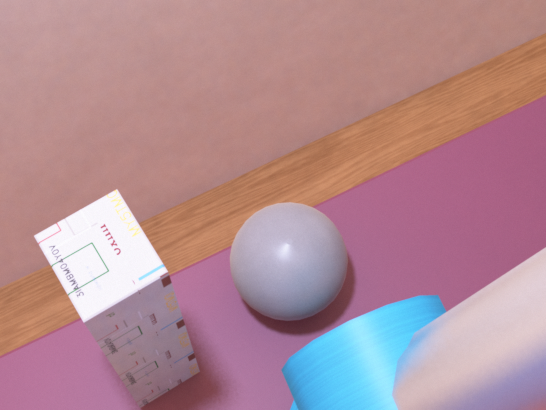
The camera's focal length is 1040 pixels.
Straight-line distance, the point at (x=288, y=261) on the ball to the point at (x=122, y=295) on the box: 15 centimetres.
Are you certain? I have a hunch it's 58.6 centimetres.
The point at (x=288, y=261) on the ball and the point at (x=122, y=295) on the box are 15 centimetres apart.
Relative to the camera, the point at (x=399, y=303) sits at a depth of 46.9 centimetres.
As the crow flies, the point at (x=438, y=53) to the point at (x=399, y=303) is 96.1 centimetres.
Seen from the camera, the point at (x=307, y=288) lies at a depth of 55.7 centimetres.
